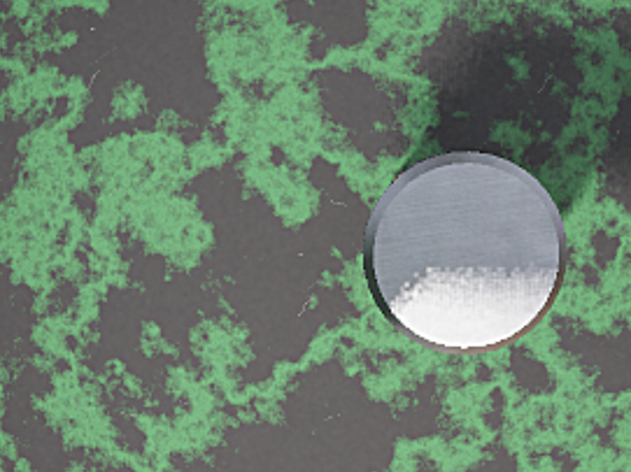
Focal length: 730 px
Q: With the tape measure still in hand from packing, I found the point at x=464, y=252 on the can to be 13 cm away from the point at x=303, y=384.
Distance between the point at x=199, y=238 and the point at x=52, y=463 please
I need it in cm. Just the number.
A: 14
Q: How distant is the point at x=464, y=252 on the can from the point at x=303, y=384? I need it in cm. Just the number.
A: 13
